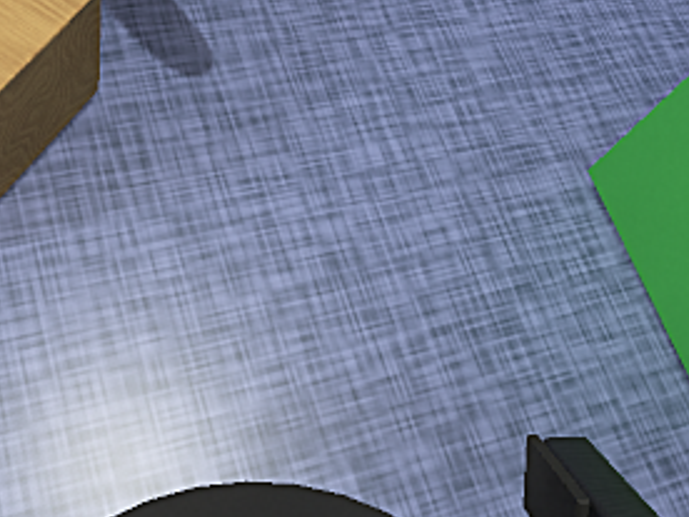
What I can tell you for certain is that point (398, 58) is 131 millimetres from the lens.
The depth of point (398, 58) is 131 millimetres.
